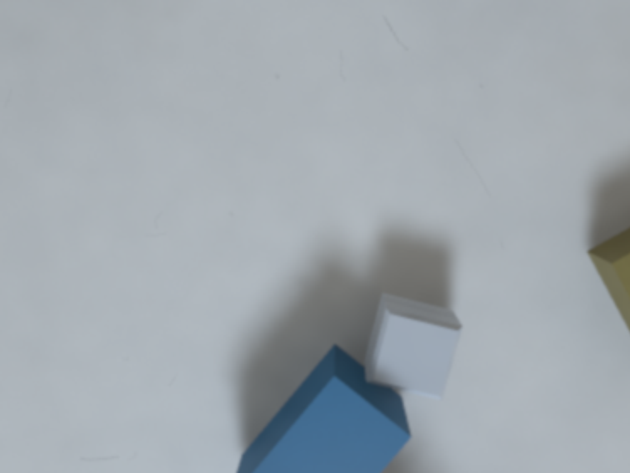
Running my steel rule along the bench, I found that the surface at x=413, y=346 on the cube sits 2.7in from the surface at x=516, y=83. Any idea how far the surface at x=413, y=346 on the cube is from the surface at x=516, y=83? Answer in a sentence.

It comes to 2.7in.

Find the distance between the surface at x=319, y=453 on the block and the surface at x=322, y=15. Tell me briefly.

Straight line: 4in.

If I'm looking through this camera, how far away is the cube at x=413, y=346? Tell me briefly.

7in.

